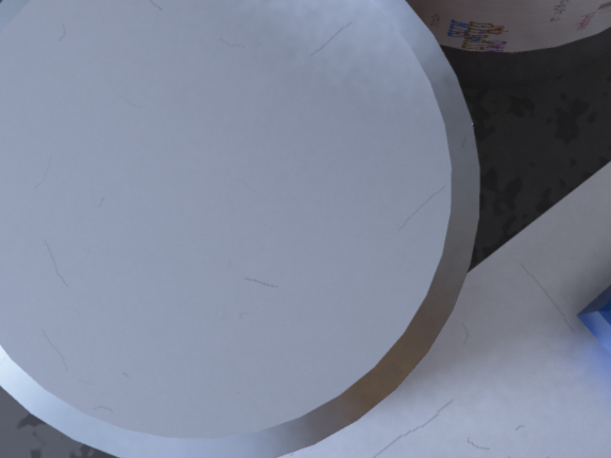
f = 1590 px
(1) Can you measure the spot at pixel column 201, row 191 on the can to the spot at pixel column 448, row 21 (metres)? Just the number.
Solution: 0.07
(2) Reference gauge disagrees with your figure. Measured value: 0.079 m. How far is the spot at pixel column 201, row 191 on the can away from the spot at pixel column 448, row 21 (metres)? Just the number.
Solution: 0.079
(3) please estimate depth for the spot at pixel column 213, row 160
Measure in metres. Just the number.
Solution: 0.235
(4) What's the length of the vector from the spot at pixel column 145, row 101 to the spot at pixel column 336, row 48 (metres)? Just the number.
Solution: 0.029
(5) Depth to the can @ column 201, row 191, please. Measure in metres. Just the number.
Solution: 0.235
